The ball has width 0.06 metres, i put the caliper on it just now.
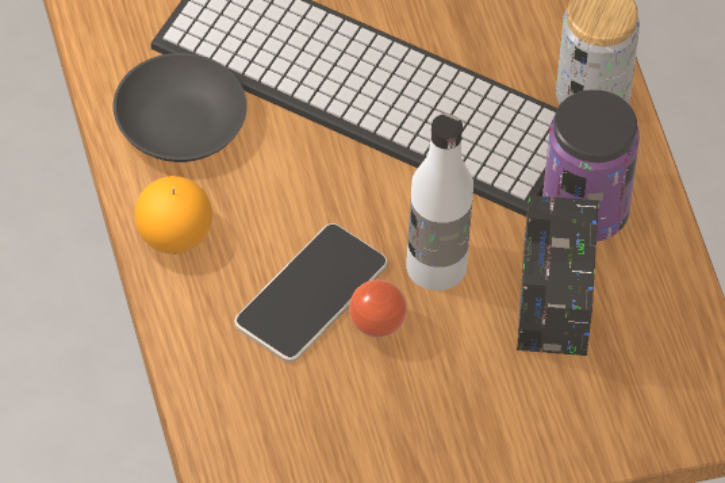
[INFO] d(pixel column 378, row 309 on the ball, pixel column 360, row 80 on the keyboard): 0.33 metres
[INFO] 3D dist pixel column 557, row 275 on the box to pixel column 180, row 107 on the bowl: 0.49 metres
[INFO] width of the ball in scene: 0.06 metres
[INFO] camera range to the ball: 5.06 metres
